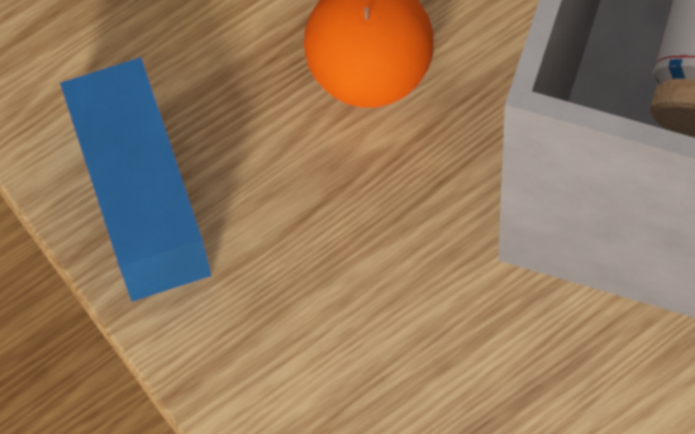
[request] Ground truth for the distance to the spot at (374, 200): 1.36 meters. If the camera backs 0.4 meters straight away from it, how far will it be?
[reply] That comes to 1.76 meters.
